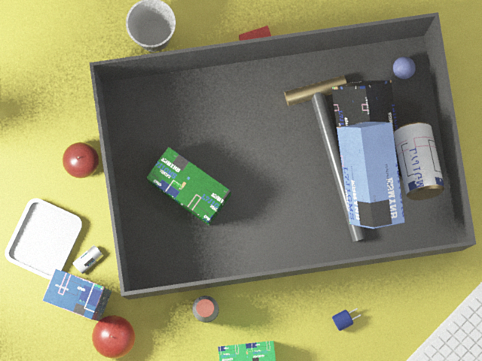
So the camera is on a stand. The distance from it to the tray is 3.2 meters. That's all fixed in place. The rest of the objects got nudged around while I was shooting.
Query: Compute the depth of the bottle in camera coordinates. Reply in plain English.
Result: Depth: 3.07 meters.
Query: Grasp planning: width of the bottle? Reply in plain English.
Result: 0.05 meters
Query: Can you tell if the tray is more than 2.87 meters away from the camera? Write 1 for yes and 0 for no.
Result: 1
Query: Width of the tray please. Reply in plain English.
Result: 0.12 meters
